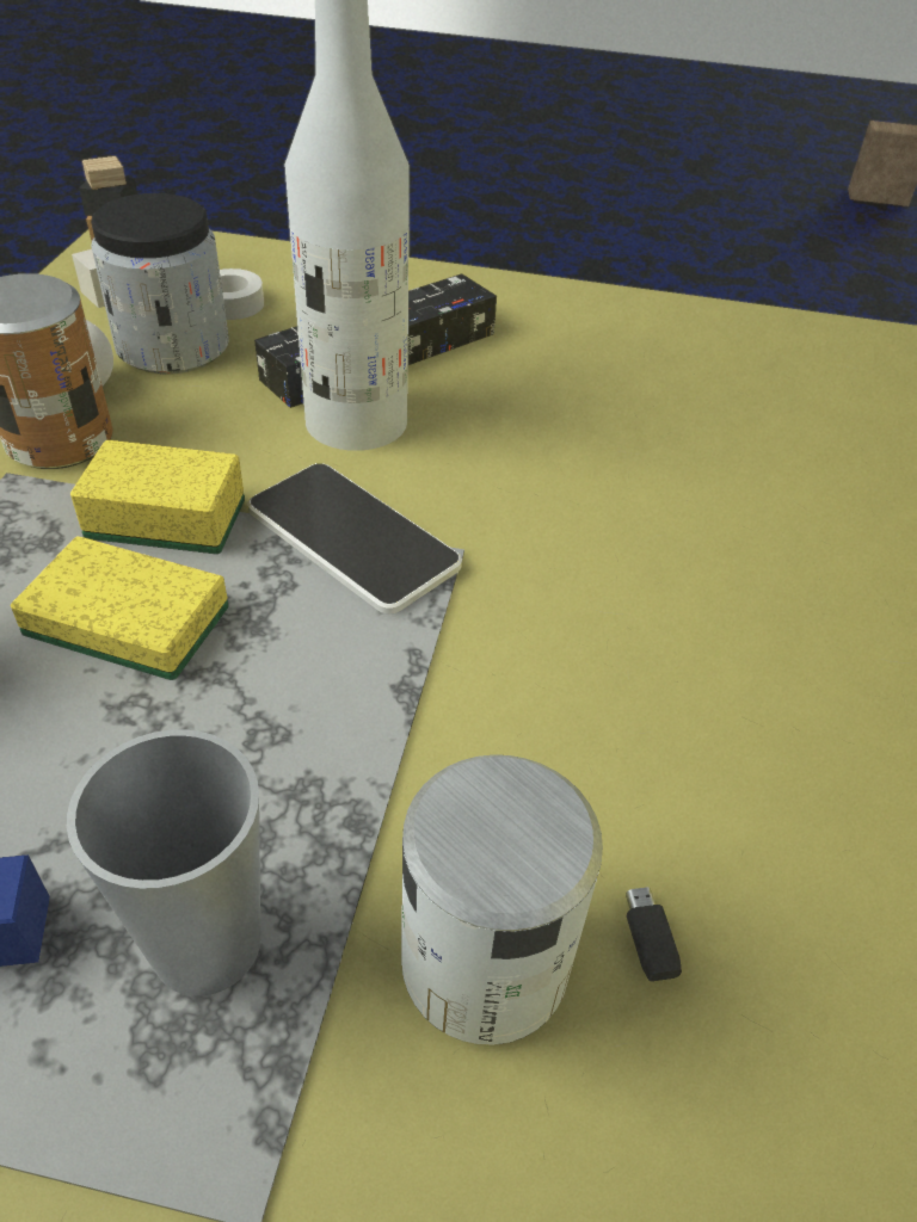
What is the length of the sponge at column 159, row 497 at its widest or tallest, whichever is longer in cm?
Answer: 10.1
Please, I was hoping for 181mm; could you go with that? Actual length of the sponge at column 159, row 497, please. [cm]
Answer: 10.1
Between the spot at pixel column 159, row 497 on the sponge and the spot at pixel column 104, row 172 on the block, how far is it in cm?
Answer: 35.2
